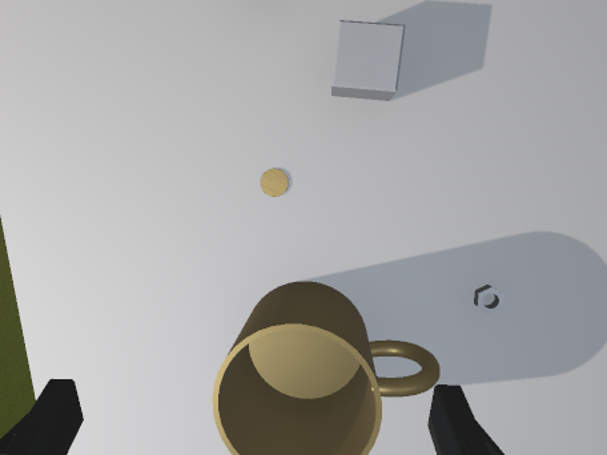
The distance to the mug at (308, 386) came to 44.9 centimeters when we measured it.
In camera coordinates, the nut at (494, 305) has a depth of 42.9 centimeters.
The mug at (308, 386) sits 44.9 centimeters from the camera.
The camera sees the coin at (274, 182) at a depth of 43.1 centimeters.
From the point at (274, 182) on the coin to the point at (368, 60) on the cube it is 13.3 centimeters.
